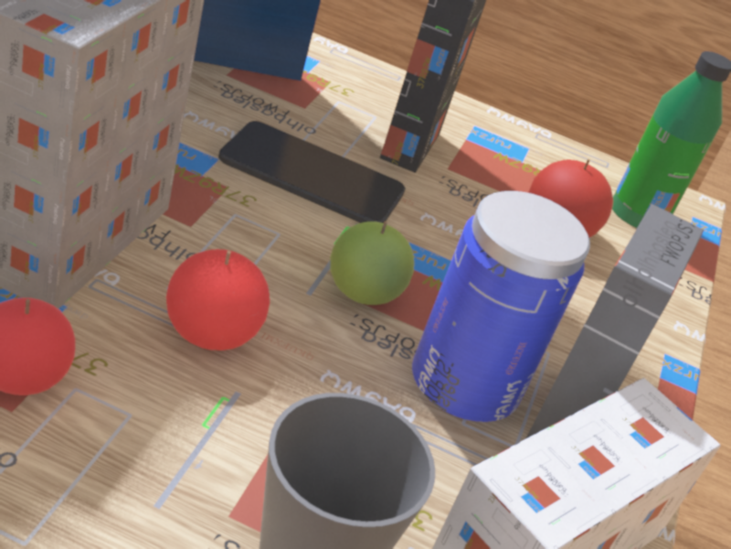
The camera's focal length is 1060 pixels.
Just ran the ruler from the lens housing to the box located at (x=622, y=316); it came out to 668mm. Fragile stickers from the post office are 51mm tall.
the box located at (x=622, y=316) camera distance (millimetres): 668
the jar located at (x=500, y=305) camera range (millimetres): 684
